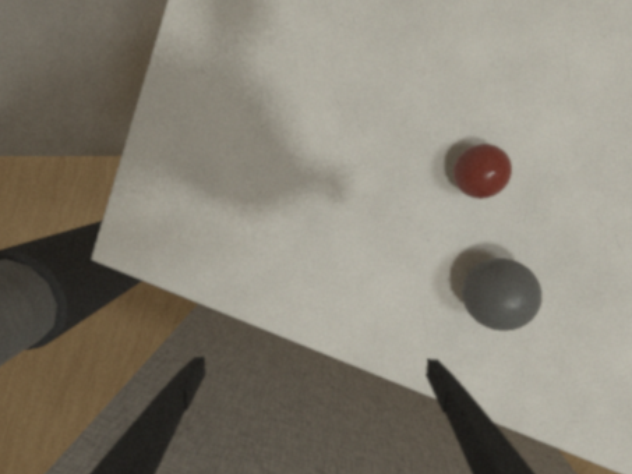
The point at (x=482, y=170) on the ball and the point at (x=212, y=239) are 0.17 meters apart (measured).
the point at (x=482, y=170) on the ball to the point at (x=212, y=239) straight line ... 0.17 meters
